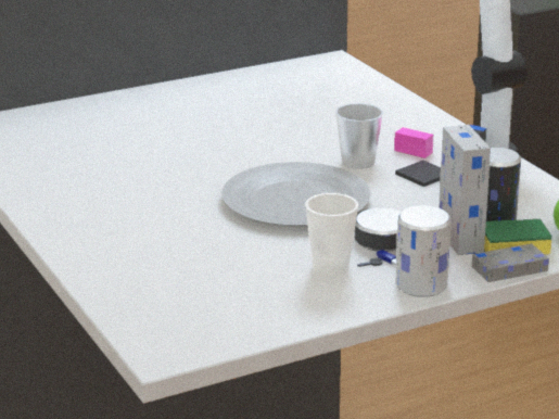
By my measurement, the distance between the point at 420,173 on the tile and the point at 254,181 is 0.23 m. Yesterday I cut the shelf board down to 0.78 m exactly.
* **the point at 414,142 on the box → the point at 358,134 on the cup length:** 0.1 m.
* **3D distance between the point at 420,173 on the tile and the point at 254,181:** 0.23 m.
